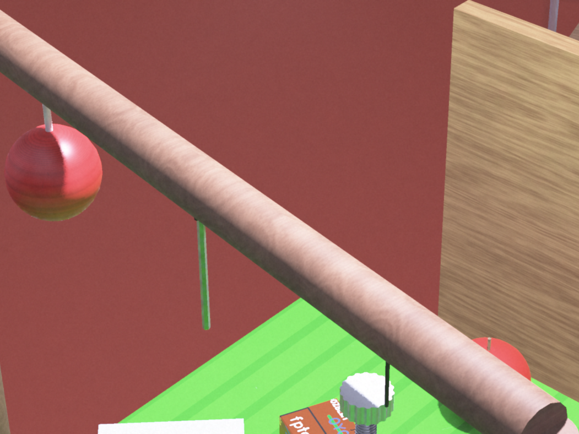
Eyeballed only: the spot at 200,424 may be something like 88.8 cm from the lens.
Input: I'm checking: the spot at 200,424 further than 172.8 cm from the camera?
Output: No
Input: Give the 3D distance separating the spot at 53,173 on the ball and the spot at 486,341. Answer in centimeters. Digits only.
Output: 53.4
